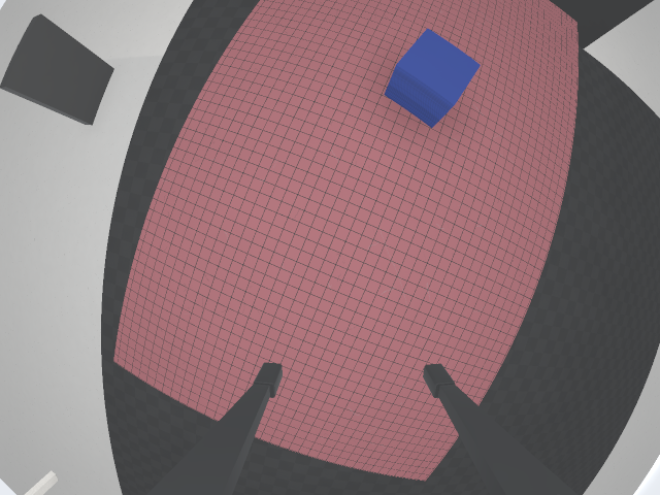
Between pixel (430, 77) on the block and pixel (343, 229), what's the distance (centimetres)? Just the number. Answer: 12.1
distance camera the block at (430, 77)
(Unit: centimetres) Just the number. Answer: 16
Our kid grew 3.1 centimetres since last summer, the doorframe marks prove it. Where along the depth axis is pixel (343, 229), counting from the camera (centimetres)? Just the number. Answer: 20.9
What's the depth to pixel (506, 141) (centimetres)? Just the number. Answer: 20.6
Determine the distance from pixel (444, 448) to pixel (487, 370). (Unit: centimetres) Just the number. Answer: 8.7
